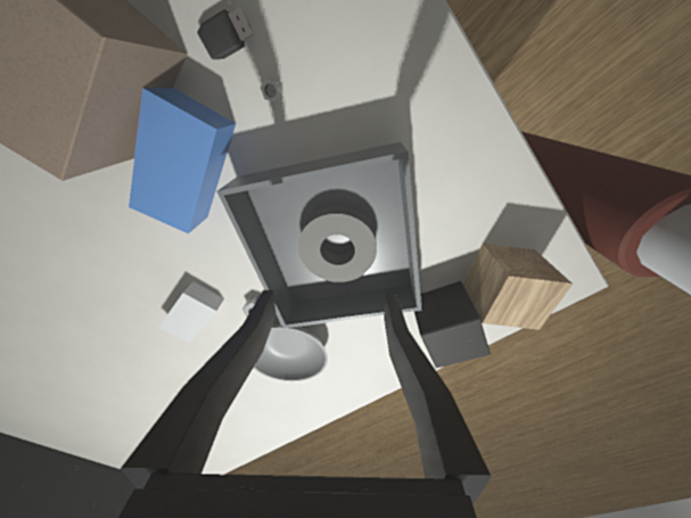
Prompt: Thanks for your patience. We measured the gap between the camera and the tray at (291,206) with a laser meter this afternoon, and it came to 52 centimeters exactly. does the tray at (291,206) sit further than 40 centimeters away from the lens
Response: Yes.

